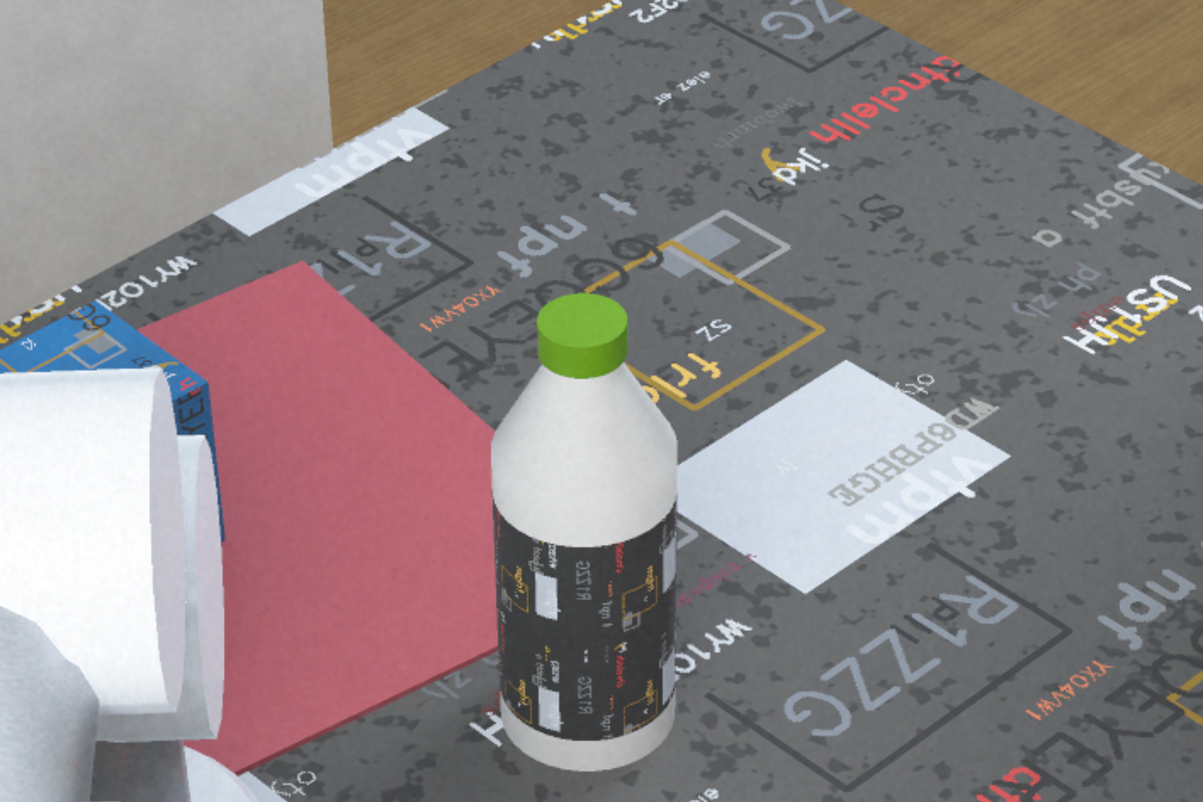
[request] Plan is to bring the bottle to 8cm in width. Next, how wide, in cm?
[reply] 6cm
